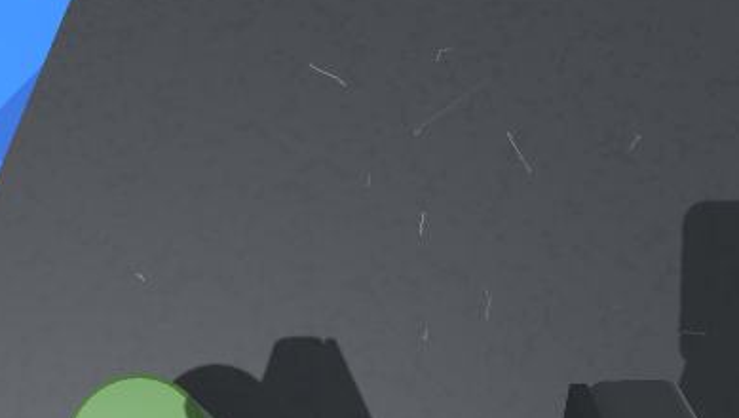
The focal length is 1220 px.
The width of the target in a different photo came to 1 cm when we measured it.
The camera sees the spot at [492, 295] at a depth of 27 cm.
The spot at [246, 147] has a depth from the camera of 28 cm.
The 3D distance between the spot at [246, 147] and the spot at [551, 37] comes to 8 cm.
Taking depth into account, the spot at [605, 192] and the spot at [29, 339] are 13 cm apart.
